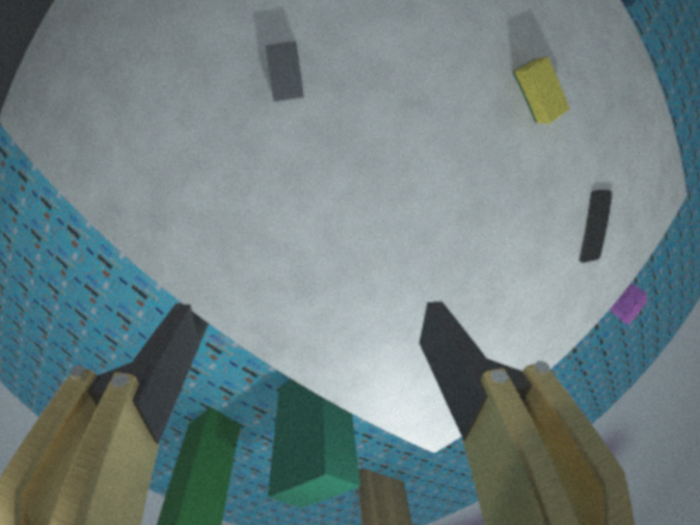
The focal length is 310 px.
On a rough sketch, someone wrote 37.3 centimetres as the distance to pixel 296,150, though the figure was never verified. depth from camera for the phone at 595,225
Around 46.9 centimetres
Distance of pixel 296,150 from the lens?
Around 37.5 centimetres
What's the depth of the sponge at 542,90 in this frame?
Around 33.5 centimetres
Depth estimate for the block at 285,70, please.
Around 31 centimetres
